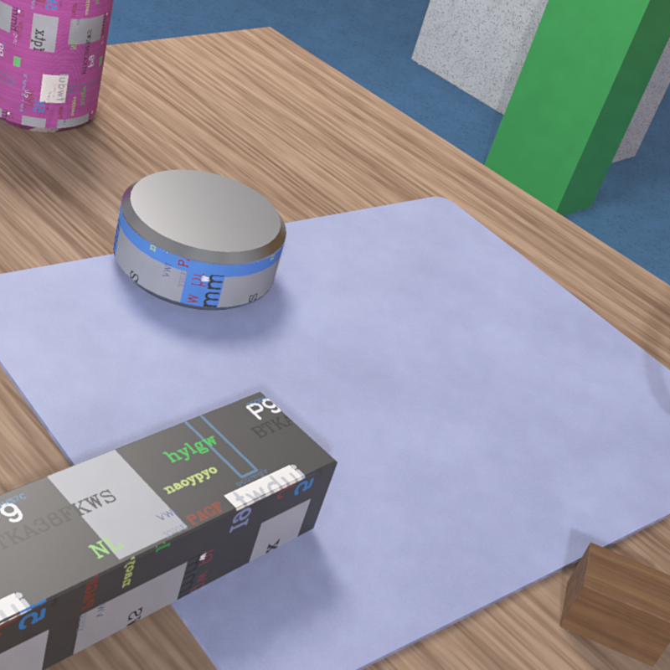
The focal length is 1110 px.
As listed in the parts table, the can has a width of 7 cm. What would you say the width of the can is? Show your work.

Real size = 7.0 cm (given)
Answer: 7.0 cm
